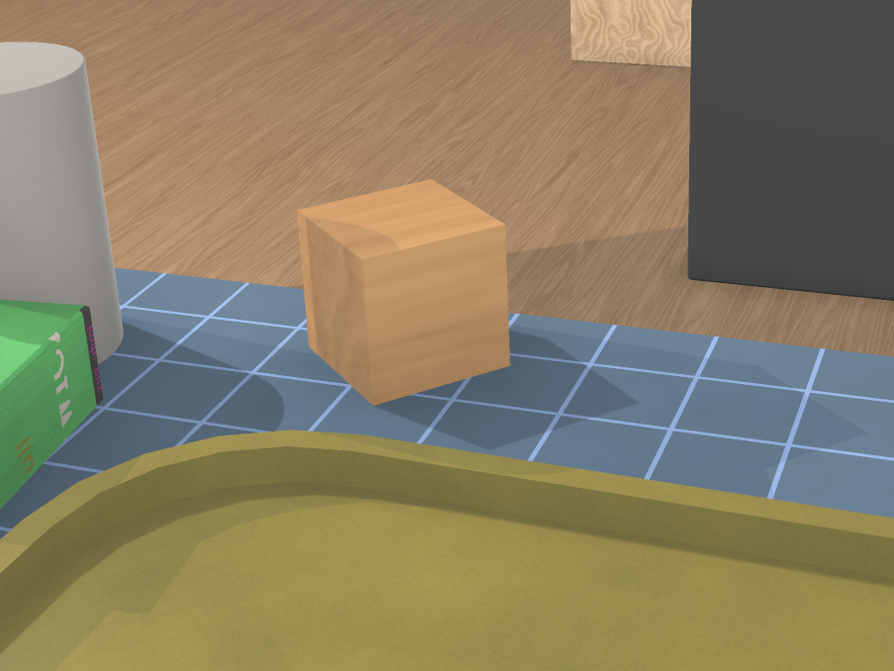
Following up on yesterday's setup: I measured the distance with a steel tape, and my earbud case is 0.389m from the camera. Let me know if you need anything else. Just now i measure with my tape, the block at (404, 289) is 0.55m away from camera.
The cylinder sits 0.552m from the camera.
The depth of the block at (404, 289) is 0.55m.
